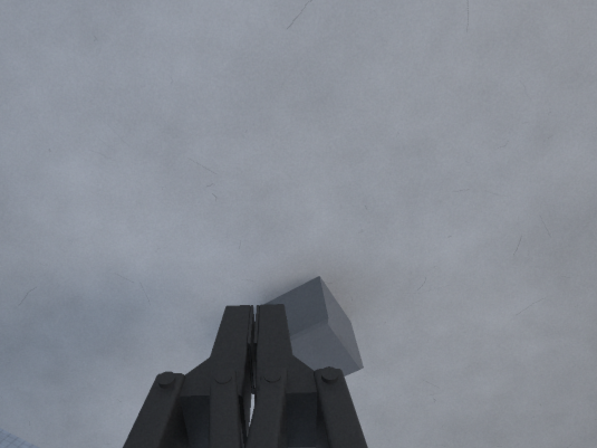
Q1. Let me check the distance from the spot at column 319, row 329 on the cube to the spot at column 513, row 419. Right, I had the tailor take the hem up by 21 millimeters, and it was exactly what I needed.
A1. Approximately 172 millimeters

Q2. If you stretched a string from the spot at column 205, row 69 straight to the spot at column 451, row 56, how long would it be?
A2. Approximately 91 millimeters

